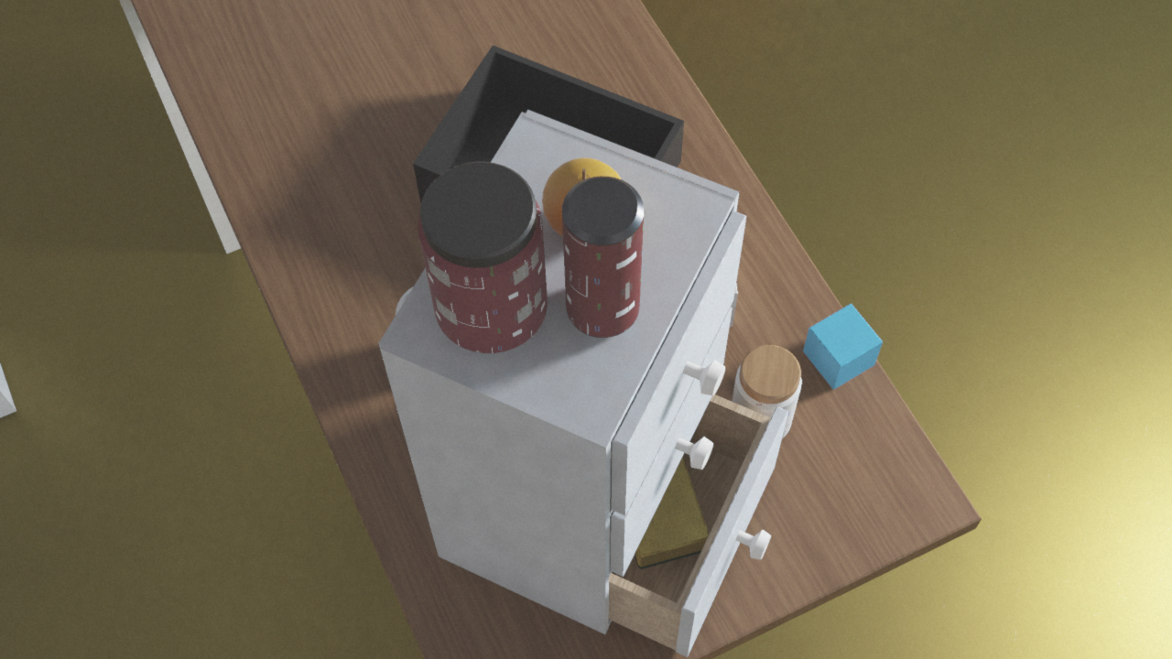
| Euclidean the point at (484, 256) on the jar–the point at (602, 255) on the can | 0.077m |
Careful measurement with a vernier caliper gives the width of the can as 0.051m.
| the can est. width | 0.051m |
